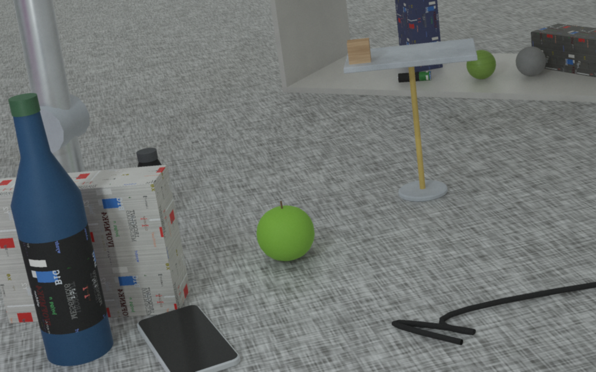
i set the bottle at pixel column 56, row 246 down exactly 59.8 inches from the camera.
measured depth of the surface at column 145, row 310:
67.5 inches.
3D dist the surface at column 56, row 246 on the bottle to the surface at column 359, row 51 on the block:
28.5 inches.
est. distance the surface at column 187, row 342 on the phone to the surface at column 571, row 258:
25.6 inches.
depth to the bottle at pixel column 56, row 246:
59.8 inches.
